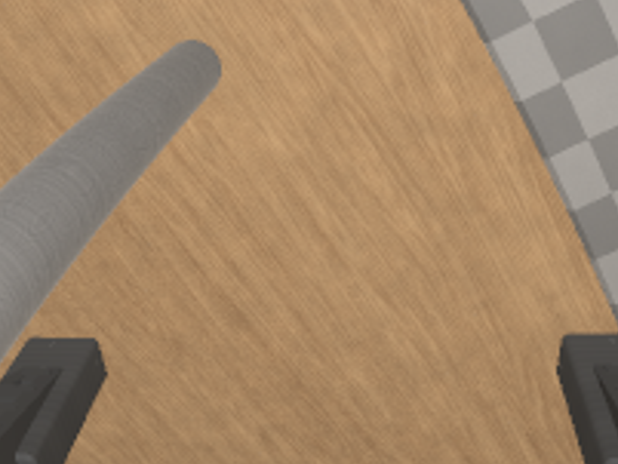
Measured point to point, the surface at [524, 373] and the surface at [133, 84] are 33.1in apart.
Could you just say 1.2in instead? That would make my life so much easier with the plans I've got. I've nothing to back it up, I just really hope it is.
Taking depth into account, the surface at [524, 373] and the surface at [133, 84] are 33.1in apart.
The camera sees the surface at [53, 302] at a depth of 50in.
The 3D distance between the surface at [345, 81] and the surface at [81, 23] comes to 16.2in.
